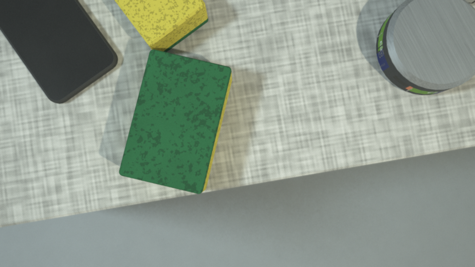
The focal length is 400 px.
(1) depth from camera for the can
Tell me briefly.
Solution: Looks like 0.333 m.
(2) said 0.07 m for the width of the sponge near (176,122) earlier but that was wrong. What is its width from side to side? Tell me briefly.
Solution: roughly 0.071 m
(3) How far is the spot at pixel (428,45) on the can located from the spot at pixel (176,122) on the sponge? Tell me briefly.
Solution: Close to 0.217 m.
